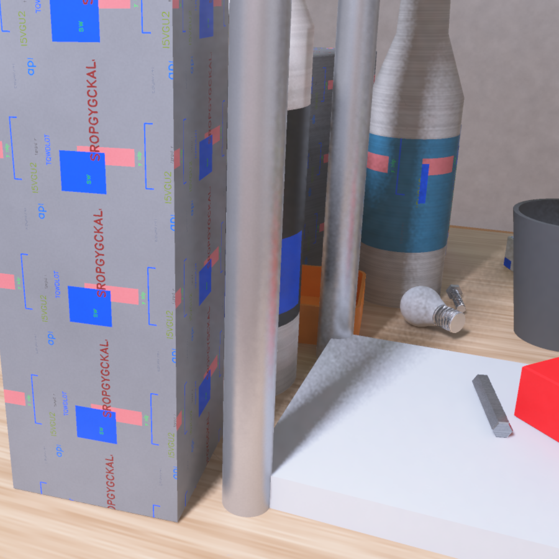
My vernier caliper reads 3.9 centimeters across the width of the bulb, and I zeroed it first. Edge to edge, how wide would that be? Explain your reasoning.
Real size ≈ 3.9 cm (given)
So the width is 3.9 cm.
